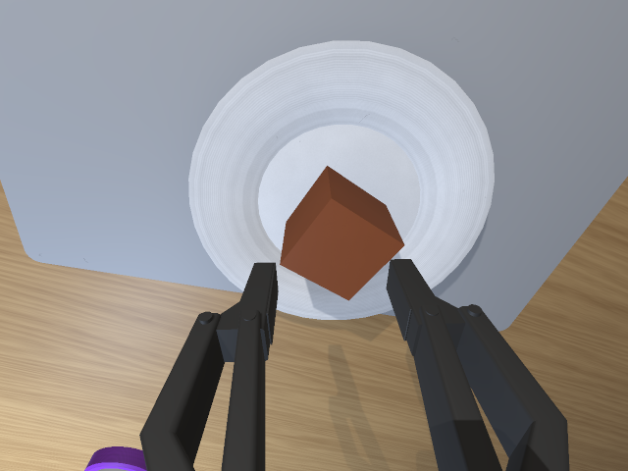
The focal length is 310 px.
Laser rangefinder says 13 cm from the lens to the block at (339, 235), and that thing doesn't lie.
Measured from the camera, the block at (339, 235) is 13 cm away.
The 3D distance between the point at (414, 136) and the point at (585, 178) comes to 10 cm.
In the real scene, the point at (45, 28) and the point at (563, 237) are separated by 27.9 cm, point to point.
